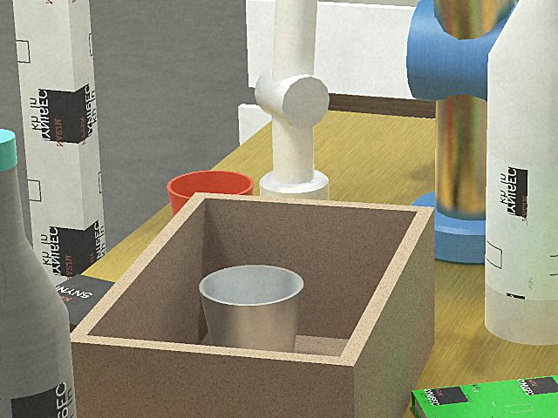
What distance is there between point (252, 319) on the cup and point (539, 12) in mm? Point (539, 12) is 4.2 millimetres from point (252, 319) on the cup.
That 4.2 millimetres doesn't fit this picture. I'd estimate 326 millimetres.
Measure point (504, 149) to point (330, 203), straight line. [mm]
about 146 millimetres
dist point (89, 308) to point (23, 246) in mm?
about 433 millimetres
